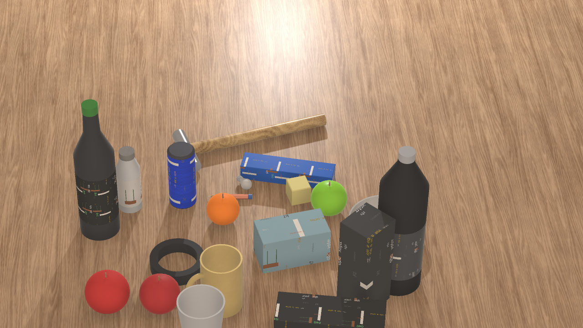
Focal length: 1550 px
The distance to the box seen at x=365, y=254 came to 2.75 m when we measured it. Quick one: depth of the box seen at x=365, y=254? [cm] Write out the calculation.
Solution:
Distance ≈ 275.0 cm (as stated)
So the depth is 275.0 cm.
